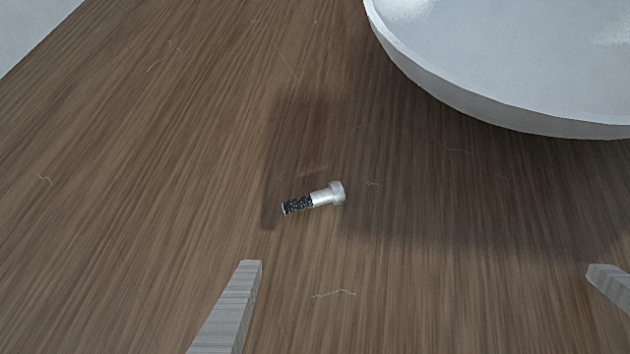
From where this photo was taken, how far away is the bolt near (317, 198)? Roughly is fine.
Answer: 10 cm
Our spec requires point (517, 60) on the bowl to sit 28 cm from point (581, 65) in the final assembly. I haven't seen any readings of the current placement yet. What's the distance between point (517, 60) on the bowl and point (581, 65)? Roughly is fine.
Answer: 2 cm
